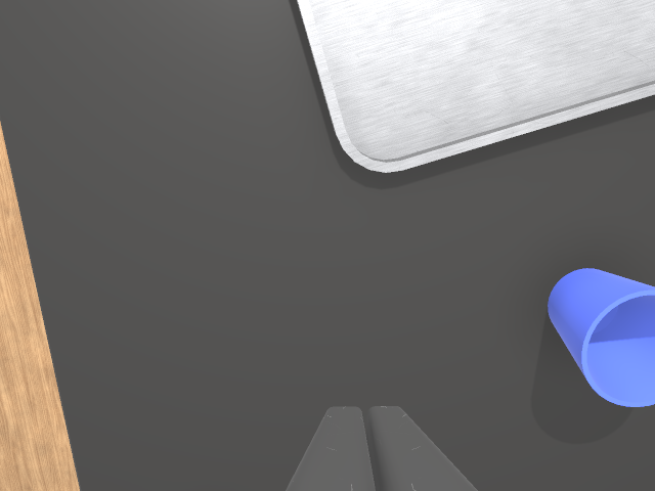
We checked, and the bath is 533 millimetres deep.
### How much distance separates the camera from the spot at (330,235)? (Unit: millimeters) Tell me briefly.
Maybe 407 millimetres.

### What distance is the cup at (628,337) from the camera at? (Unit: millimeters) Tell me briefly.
Estimated at 407 millimetres.

